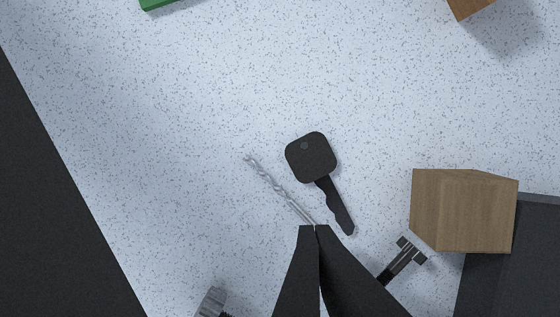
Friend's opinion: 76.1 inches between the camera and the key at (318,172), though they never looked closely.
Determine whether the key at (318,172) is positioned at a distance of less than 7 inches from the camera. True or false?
True

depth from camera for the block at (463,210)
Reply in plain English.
Maybe 4.6 inches.

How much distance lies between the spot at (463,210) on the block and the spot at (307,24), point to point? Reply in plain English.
Straight line: 4 inches.

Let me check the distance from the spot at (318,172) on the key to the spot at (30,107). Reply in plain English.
The distance is about 49.7 inches.

